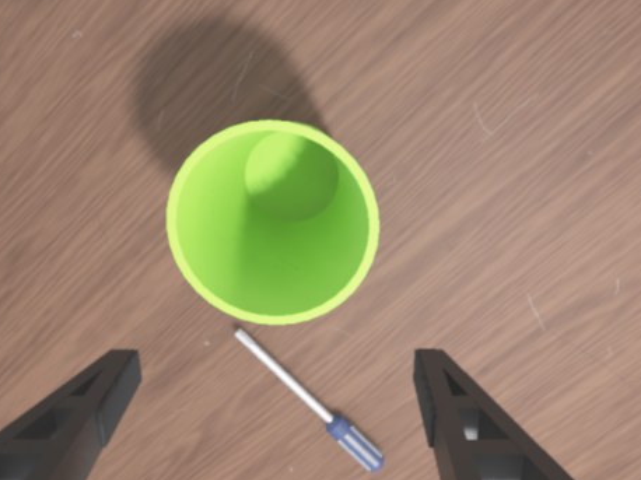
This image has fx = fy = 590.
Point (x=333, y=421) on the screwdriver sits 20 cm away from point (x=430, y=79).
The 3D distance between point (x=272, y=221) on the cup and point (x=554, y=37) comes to 16.8 cm.
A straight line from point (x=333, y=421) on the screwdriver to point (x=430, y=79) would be 20 cm long.
